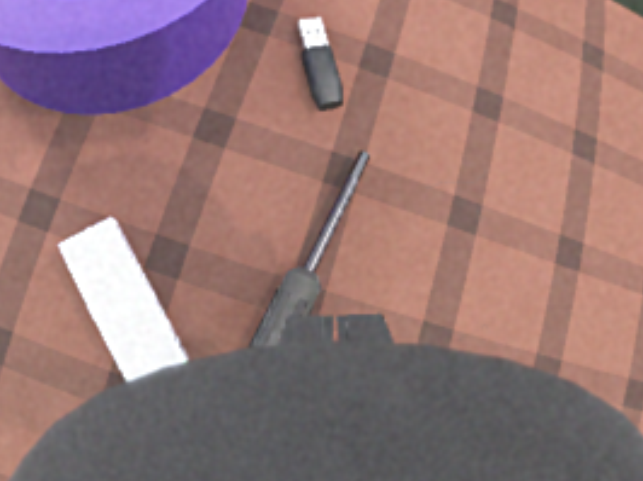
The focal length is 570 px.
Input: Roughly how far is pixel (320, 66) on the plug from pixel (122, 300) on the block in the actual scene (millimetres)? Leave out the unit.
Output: 107
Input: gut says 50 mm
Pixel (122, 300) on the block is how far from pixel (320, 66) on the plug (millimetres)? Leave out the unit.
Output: 107
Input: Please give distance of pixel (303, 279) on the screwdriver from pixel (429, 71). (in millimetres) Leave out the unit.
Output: 101
